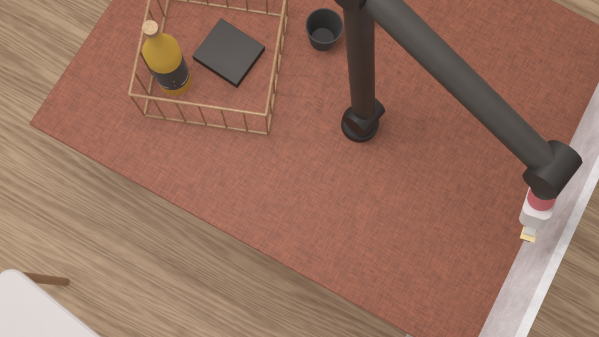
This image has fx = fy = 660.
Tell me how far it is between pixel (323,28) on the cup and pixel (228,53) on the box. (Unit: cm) Around 23.8 centimeters.
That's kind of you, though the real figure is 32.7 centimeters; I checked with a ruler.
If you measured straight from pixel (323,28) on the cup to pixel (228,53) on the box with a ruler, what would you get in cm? I get 32.7 centimeters.
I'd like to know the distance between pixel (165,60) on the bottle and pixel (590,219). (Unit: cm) It comes to 233 centimeters.
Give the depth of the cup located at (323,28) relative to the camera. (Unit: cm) Depth: 220.5 centimeters.
